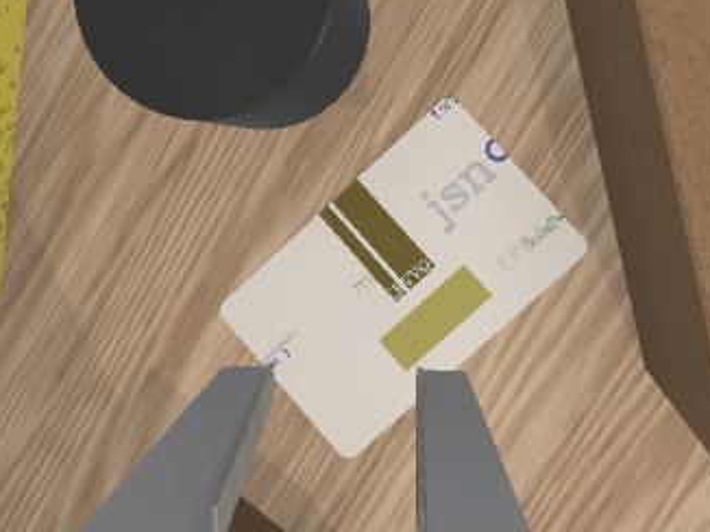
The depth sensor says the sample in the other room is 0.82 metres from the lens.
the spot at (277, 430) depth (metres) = 0.19
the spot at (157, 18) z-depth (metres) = 0.14
